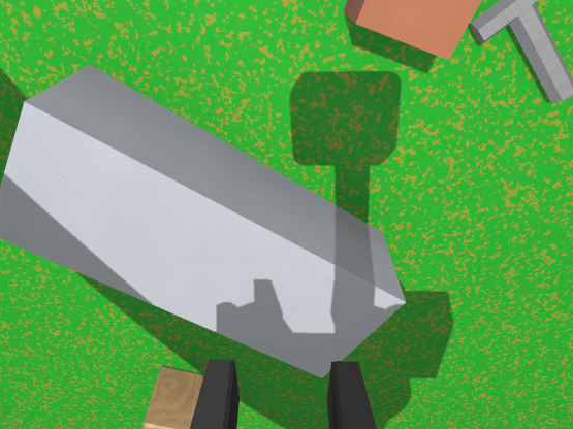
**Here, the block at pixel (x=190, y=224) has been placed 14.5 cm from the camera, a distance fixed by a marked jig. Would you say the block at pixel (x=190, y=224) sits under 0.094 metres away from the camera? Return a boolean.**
false

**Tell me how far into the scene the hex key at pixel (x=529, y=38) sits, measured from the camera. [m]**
~0.153 metres

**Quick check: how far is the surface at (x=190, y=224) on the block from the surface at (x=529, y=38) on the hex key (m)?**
~0.137 metres

